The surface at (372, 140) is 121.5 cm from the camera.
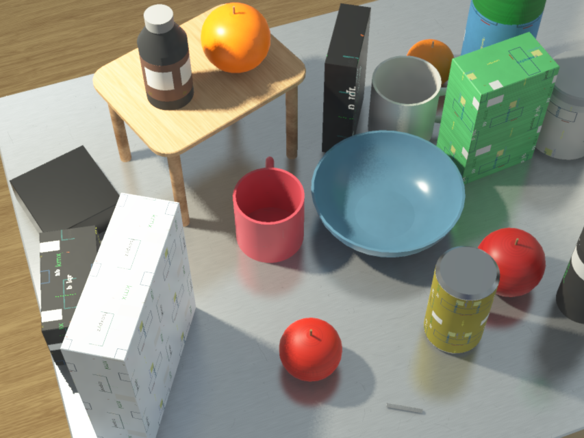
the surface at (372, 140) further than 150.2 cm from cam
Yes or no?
No.
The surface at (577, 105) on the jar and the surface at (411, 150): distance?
20.4 cm
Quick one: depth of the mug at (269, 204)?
120 cm from the camera.
